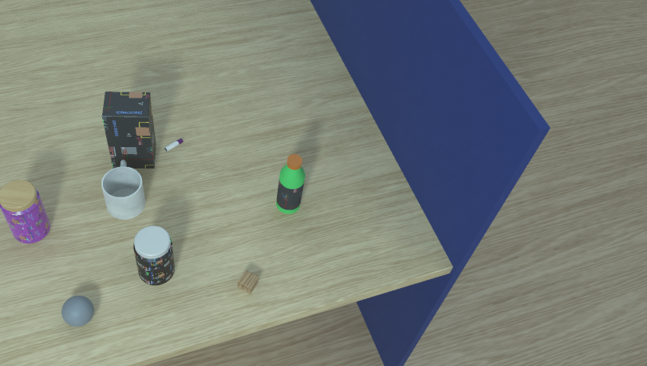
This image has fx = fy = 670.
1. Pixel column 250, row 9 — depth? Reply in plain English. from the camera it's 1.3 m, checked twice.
No need to estimate: it's 1.3 m.
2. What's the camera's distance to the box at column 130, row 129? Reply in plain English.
The camera is 0.97 m from the box at column 130, row 129.
